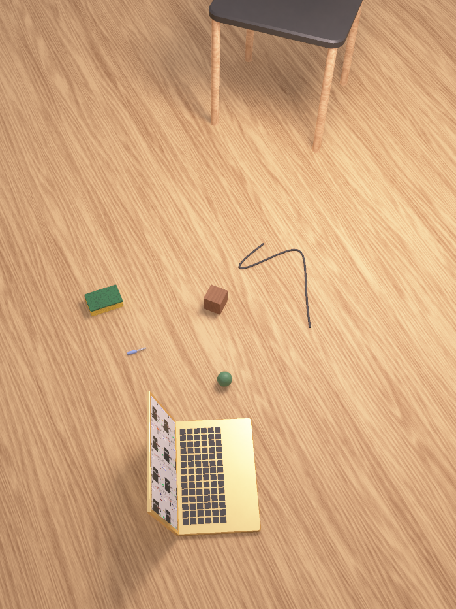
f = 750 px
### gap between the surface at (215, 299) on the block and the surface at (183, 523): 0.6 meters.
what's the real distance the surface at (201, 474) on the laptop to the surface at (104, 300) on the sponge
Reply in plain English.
It comes to 0.56 meters.

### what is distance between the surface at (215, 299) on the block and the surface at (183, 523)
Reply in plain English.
Straight line: 0.6 meters.

